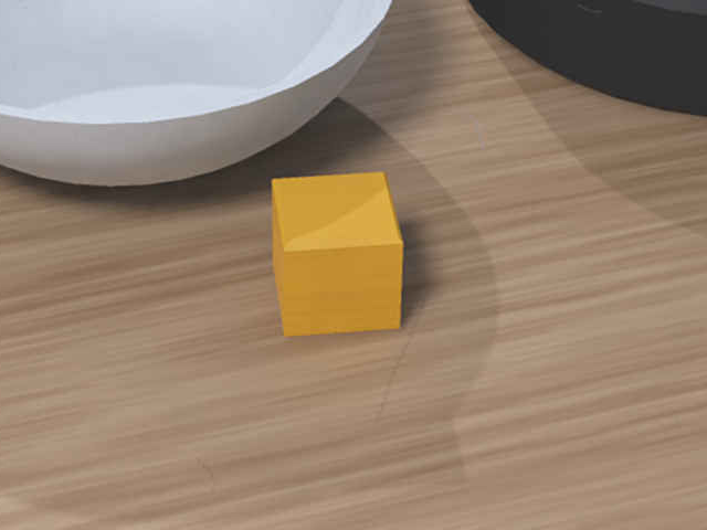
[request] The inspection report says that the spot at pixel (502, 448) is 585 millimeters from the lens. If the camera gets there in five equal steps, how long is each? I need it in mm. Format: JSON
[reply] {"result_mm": 117}
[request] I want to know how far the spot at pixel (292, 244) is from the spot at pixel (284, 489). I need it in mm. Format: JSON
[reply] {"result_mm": 72}
